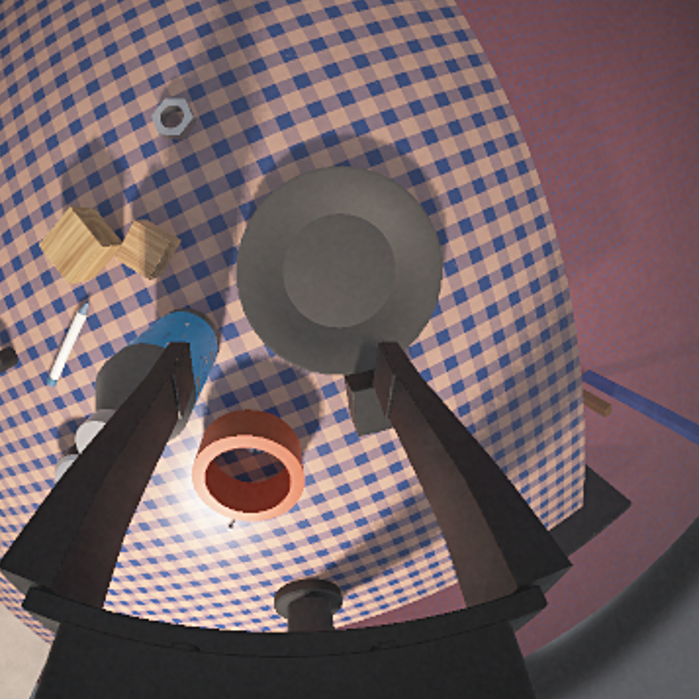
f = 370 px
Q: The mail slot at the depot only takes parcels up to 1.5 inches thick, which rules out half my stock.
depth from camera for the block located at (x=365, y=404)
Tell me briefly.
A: Around 12.3 inches.
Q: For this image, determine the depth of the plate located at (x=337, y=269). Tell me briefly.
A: 12.2 inches, roughly.
